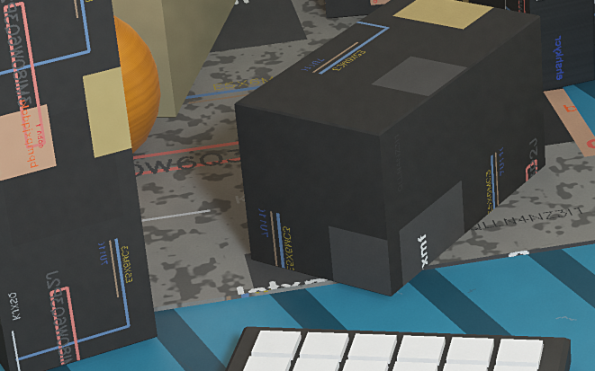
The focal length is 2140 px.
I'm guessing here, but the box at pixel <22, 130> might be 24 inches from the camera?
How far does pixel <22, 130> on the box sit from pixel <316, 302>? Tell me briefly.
~6 inches
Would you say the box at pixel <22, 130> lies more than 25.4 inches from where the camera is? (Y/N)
Y.
